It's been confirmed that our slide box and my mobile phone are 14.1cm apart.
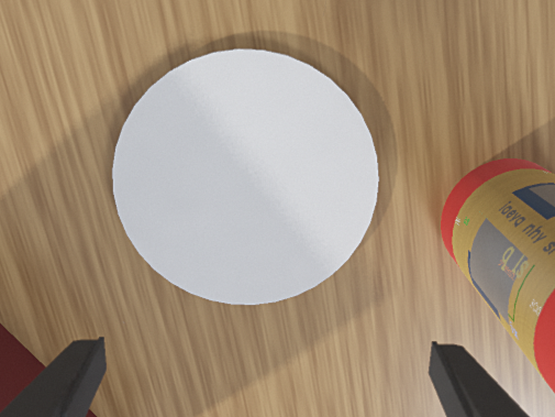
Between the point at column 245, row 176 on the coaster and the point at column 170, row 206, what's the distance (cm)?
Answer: 3
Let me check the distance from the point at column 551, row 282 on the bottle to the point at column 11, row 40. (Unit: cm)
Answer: 18.4
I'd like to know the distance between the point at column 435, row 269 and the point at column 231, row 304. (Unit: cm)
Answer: 8.1
